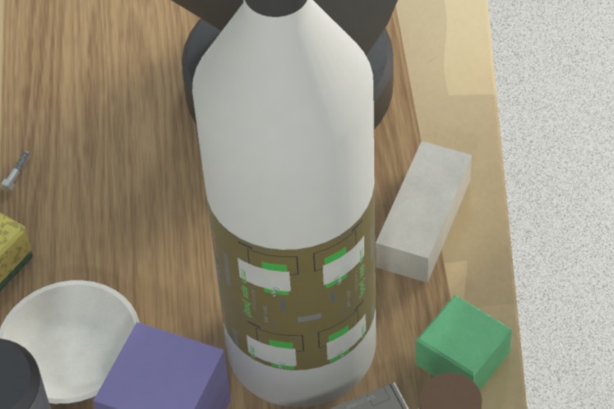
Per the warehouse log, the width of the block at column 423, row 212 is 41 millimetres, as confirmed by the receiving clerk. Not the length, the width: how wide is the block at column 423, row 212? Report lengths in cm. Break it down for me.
Real size ≈ 4.1 cm (given)
Answer: 4.1 cm
